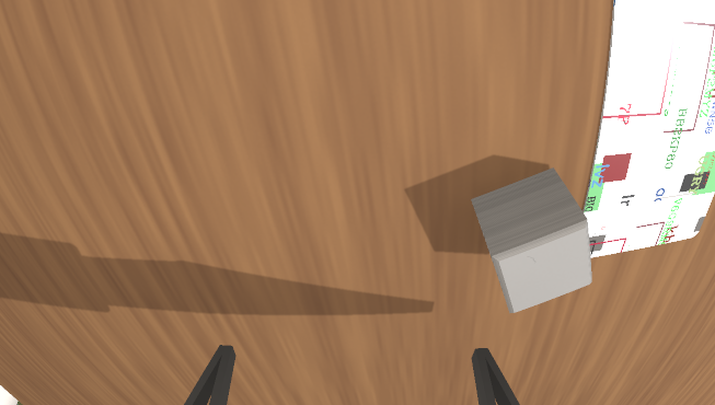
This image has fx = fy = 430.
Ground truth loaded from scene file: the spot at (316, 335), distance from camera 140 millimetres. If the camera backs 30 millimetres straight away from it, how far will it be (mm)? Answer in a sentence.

Going by the figure you gave, it's 170 millimetres.

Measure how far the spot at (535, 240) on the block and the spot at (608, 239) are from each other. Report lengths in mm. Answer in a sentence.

I get 49 millimetres.

